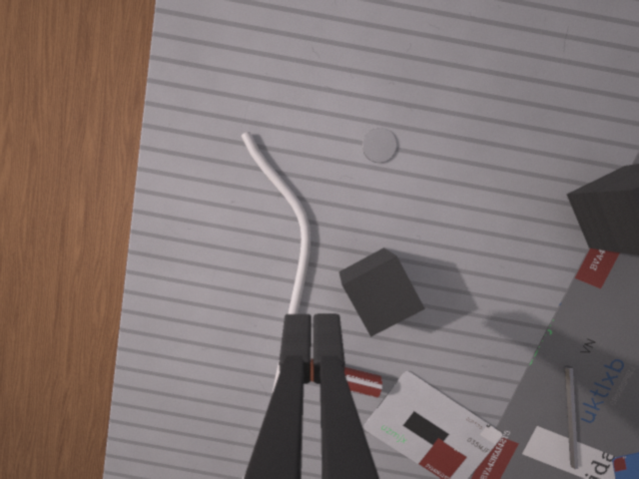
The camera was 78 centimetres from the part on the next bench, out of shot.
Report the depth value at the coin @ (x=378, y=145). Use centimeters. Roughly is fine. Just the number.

18

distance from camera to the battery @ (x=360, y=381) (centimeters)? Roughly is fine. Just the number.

19

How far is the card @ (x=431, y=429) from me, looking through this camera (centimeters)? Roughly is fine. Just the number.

21

